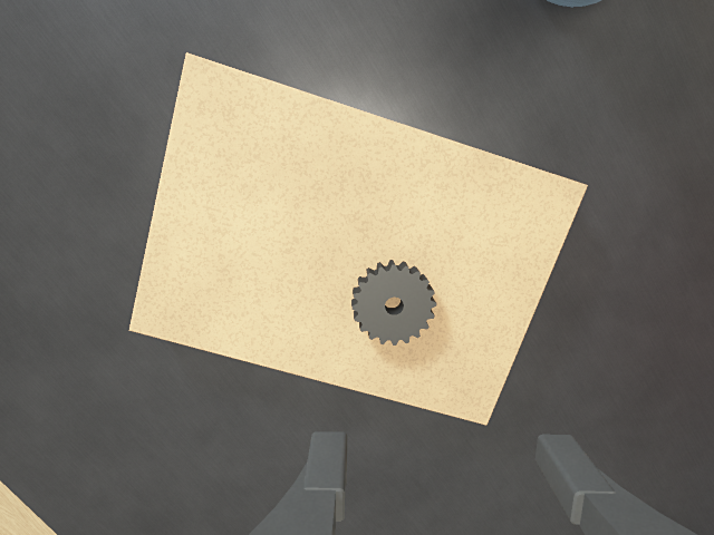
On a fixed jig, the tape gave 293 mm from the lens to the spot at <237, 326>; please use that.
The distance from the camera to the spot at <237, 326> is 293 mm.
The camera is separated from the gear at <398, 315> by 280 mm.
